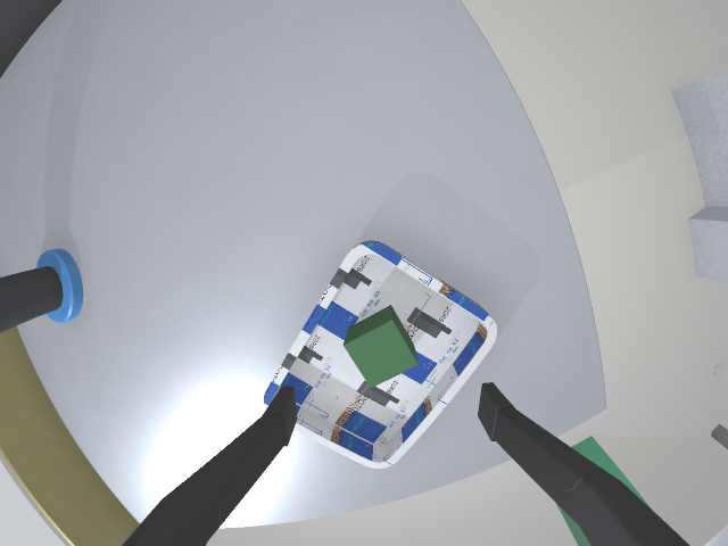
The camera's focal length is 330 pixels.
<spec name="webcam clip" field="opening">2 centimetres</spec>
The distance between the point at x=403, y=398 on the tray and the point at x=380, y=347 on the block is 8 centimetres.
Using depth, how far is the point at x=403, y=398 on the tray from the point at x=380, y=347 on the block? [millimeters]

It's 80 mm, as stated.

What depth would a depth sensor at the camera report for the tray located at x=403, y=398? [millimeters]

It's 280 mm away.

